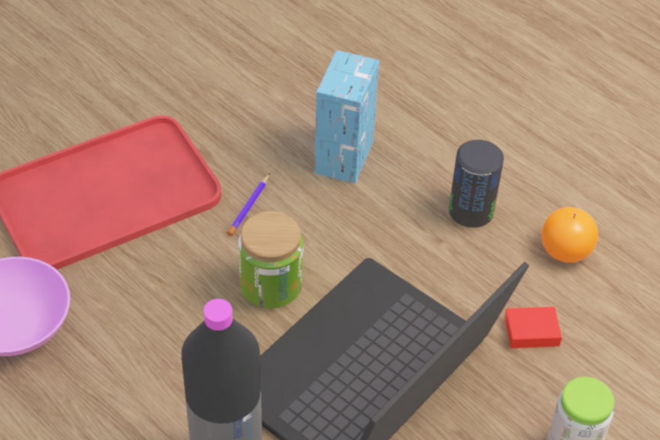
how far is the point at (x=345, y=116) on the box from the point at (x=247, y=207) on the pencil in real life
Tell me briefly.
roughly 0.6ft
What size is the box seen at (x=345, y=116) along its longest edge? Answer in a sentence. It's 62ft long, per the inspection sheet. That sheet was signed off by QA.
It looks closer to 0.6ft, so I'd double-check that 62ft.
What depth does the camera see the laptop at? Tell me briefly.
Depth: 5.7ft.
